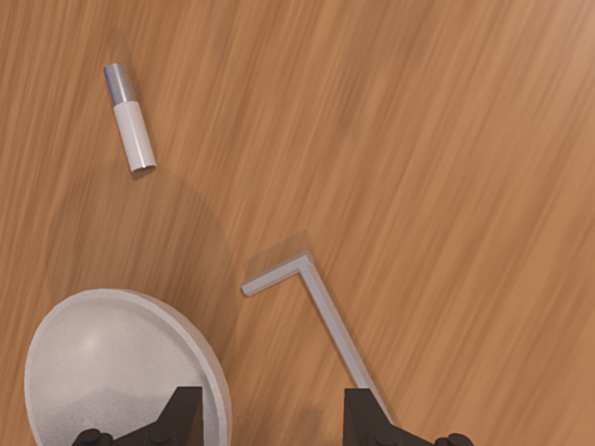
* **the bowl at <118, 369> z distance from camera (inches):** 8.7
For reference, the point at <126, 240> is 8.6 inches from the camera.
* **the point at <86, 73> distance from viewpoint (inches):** 8.6
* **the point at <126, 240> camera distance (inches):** 8.6
